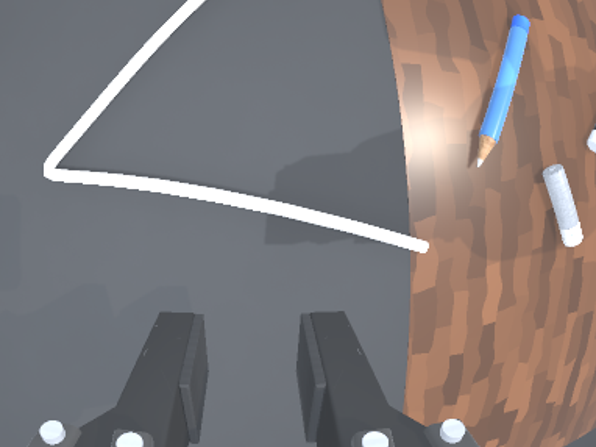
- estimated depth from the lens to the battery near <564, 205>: 18 centimetres
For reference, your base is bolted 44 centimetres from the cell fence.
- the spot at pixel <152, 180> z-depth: 15 centimetres
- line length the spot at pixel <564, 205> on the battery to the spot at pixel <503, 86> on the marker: 8 centimetres
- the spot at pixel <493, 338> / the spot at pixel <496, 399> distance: 5 centimetres
